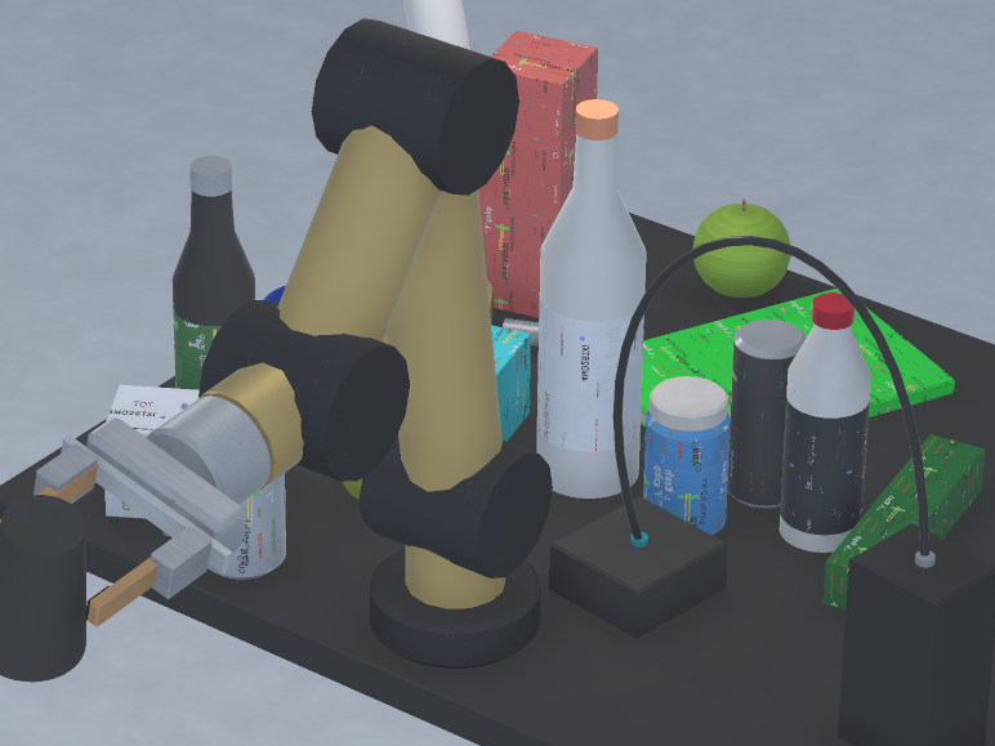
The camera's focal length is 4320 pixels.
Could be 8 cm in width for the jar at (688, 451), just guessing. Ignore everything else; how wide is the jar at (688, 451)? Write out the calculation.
Depth ≈ 308.1 cm
Opposite edges: (644, 453), (728, 457)
Size in the image = √((728 − 644)² + (457 − 453)²) = 84 px
Actual size = depth × size in the image ÷ focal length = 308.1 × 84 ÷ 4320 = 6.0 cm
